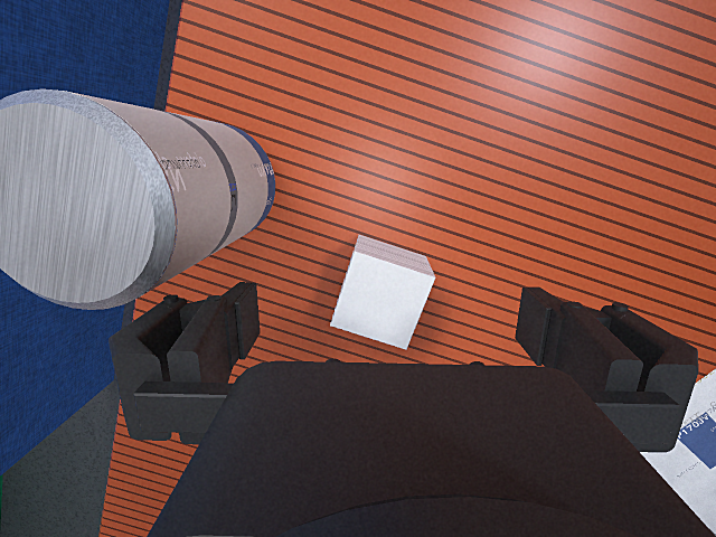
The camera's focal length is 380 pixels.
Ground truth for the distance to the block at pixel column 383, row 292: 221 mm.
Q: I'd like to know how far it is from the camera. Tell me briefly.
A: 221 mm.
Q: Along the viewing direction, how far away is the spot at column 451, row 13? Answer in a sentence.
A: The camera is 221 mm from the spot at column 451, row 13.
